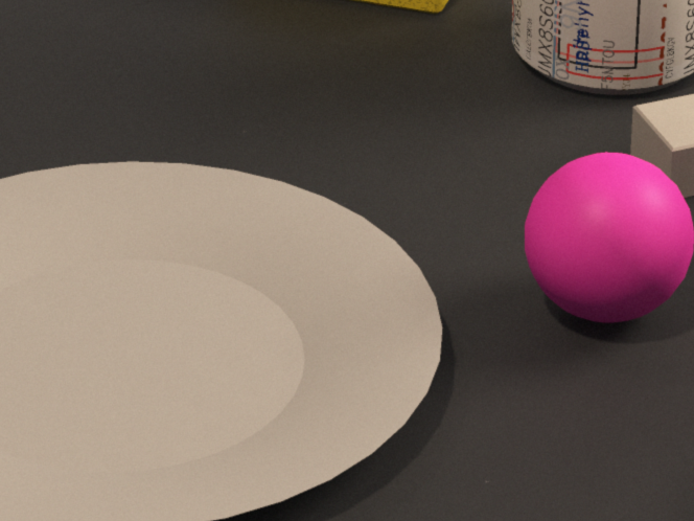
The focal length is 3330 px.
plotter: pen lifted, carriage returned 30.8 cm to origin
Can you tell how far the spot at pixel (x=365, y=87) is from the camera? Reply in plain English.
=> 124.8 cm.
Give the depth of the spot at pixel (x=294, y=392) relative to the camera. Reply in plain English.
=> Roughly 107.8 cm.
